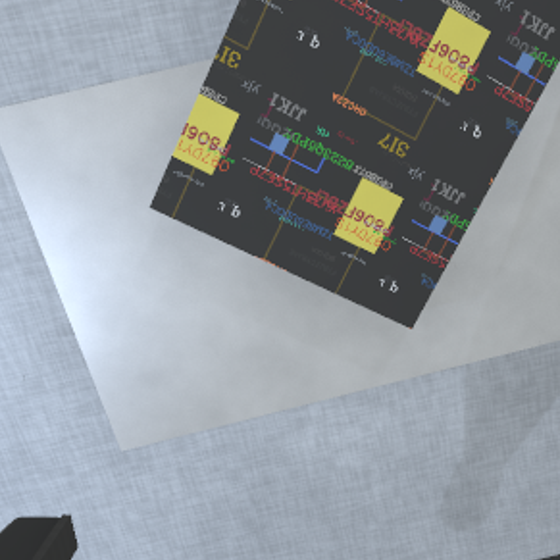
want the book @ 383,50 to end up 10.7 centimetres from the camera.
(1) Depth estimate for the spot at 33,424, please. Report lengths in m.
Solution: 0.395 metres
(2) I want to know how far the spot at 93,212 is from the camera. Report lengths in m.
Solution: 0.356 metres
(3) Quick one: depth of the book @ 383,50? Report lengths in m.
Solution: 0.296 metres
